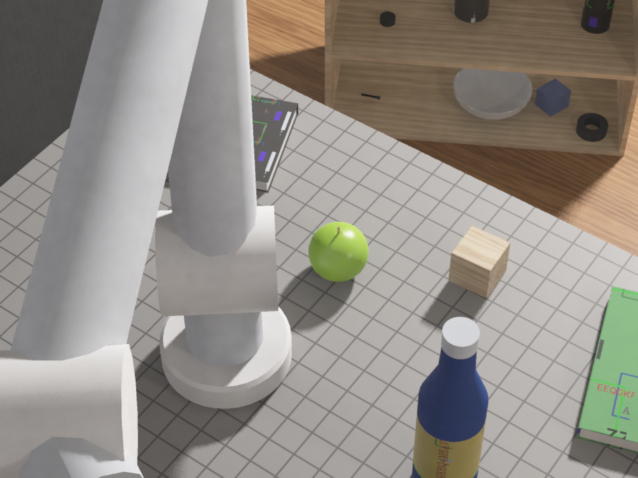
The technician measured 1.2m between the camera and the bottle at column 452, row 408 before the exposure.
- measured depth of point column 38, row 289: 0.966m
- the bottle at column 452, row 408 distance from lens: 1.2m
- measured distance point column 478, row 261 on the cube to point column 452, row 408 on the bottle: 0.286m
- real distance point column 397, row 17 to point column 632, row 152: 0.503m
